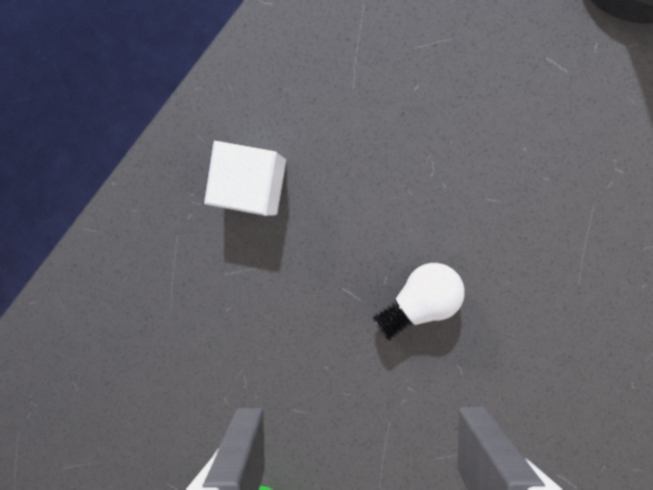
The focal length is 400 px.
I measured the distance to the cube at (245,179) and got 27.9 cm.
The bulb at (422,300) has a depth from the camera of 28.4 cm.
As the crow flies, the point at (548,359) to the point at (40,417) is 43.3 cm.
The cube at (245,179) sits 27.9 cm from the camera.
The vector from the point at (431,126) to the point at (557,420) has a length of 25.4 cm.
